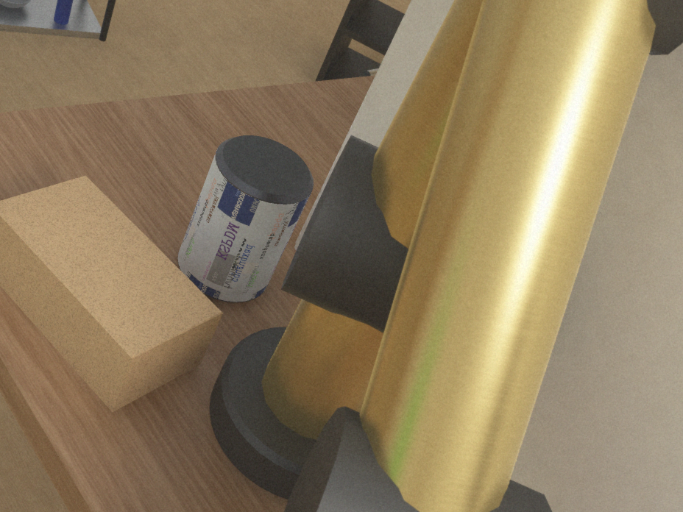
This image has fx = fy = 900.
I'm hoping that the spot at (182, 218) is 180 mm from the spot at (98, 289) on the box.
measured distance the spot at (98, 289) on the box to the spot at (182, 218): 178 mm.
